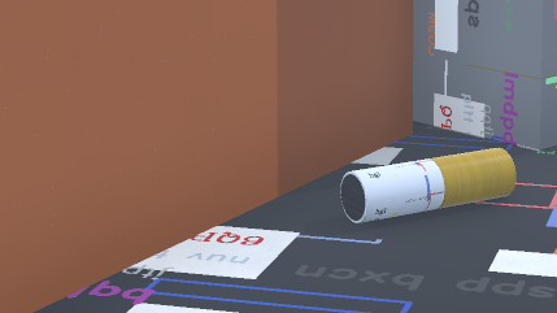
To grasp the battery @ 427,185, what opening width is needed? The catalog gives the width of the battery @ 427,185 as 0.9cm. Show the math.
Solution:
Real size ≈ 0.9 cm, as given
No estimate is needed, so the answer is 0.9 cm.
